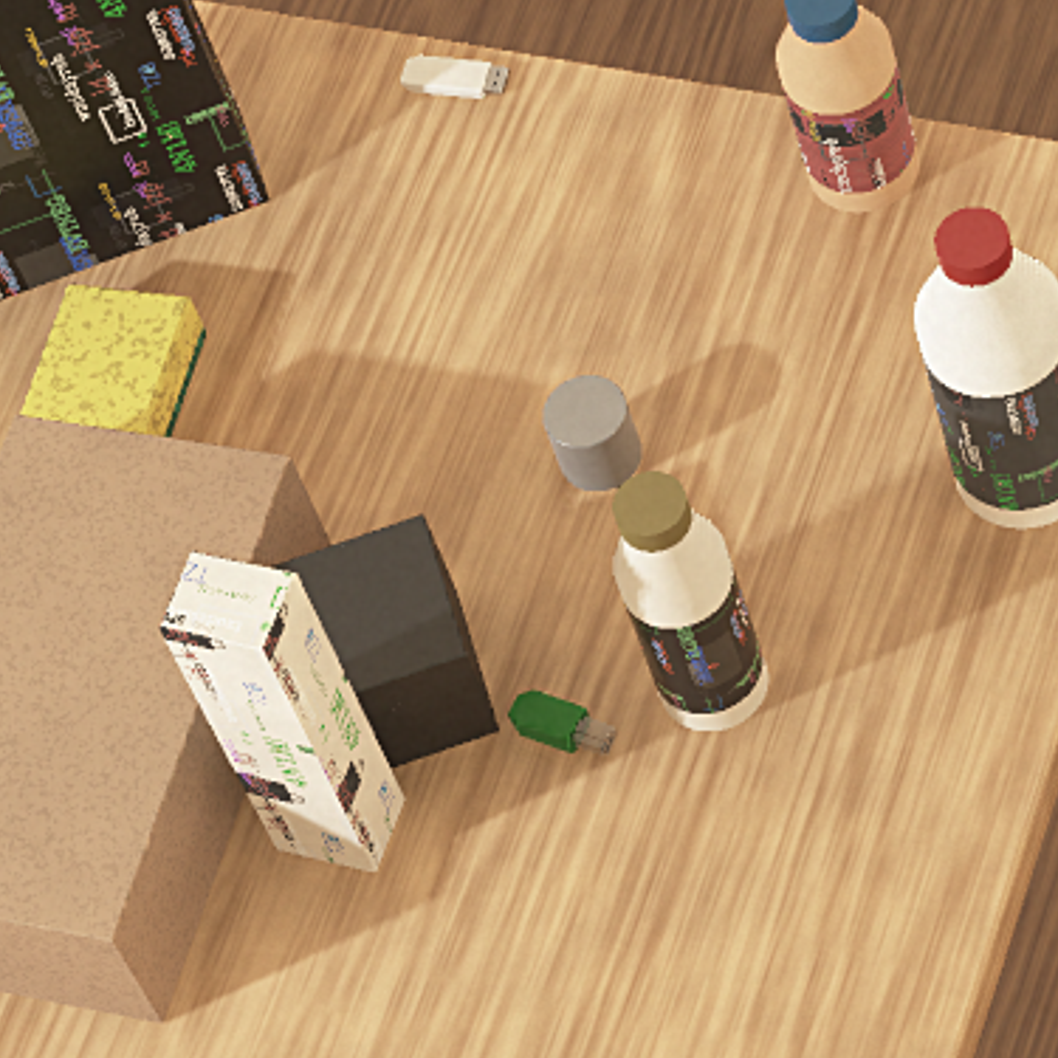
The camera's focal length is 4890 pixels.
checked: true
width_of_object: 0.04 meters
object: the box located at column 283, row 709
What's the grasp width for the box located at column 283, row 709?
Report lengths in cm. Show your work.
True size ≈ 4.0 cm, as given
No estimate is needed, so the answer is 4.0 cm.
